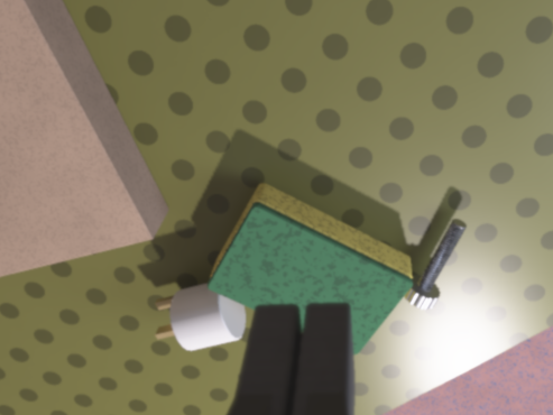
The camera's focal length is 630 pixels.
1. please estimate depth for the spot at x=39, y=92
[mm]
345 mm
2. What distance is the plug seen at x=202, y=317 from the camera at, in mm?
407 mm
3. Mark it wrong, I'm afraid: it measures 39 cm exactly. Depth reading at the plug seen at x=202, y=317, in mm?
390 mm
